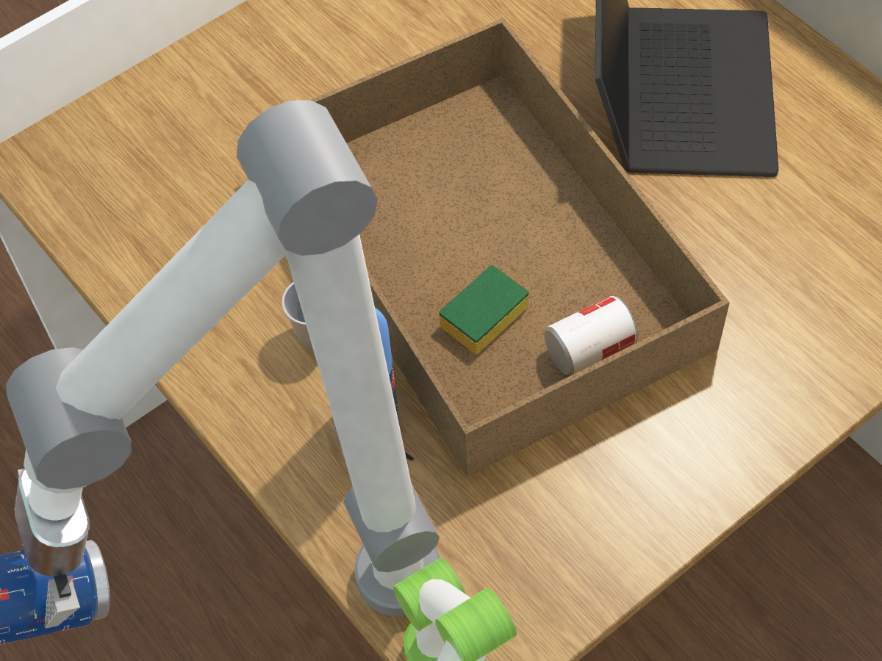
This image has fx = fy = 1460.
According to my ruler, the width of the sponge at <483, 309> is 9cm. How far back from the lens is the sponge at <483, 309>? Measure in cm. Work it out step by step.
Actual size ≈ 9.0 cm (as stated)
Edges: (465, 289), (503, 329)
Size in pixels = √((503 - 465)² + (329 - 289)²) = 55 px
Depth = focal length · actual size / size in pixels = 1460 · 9.0 / 55 = 238.9 cm
